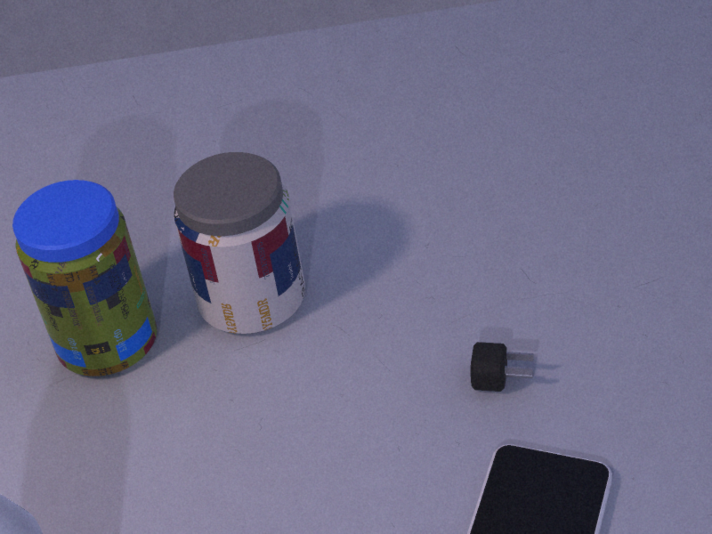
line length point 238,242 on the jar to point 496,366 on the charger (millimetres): 192
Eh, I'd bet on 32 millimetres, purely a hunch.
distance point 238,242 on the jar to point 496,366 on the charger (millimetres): 192
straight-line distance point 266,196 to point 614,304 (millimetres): 261
